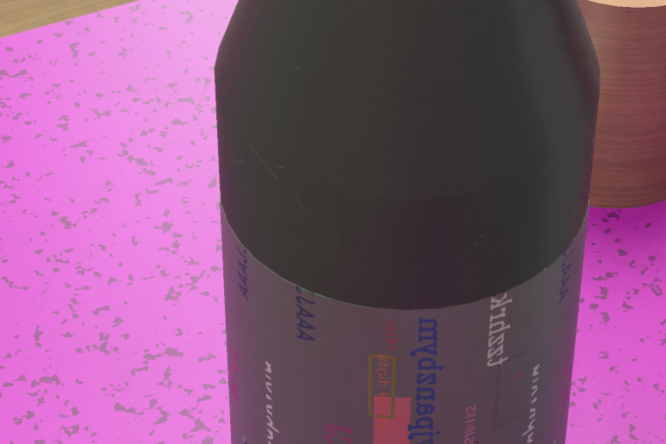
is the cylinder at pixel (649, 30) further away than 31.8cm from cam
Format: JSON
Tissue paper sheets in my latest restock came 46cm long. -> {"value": true}
